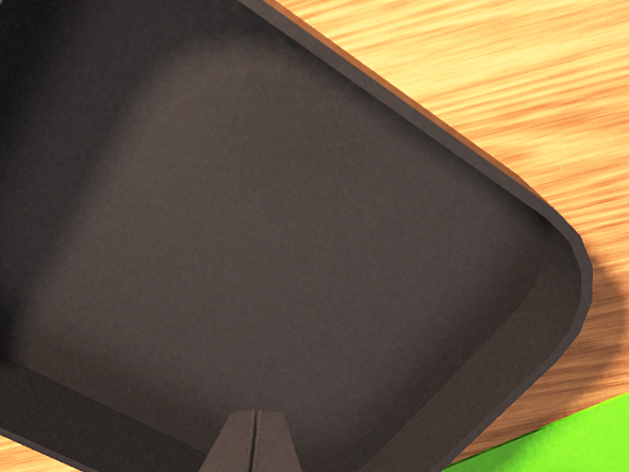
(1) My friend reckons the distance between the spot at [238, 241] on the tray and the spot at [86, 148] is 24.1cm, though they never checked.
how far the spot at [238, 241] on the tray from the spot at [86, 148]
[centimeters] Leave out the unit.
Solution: 7.2
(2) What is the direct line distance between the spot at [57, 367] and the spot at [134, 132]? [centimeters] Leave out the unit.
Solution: 12.6
